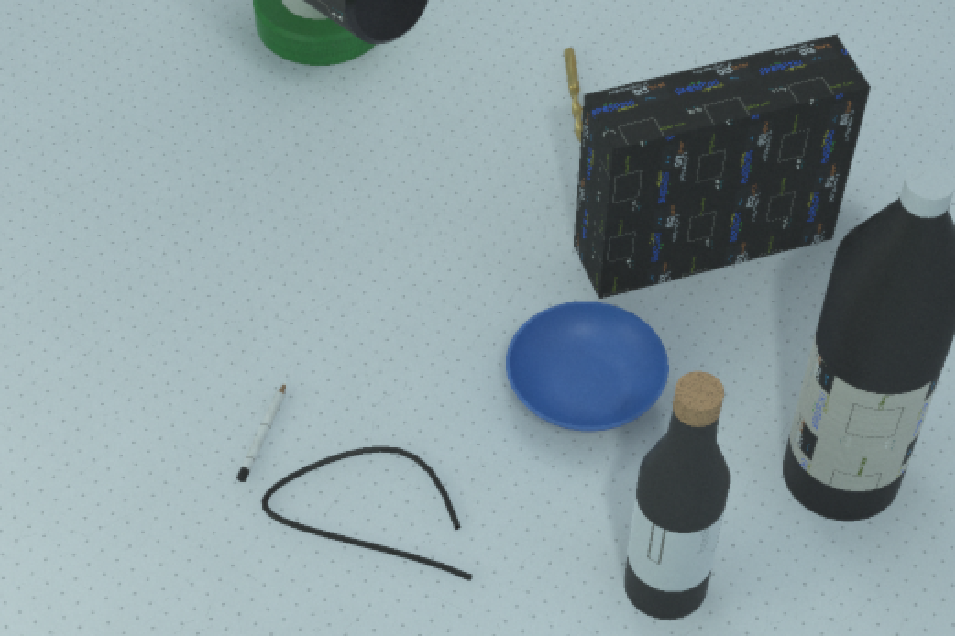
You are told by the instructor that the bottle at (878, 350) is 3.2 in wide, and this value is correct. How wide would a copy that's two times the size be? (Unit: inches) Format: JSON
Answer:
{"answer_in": 6.4}
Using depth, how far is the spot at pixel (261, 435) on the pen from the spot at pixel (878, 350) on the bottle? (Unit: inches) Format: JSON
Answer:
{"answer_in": 17.9}
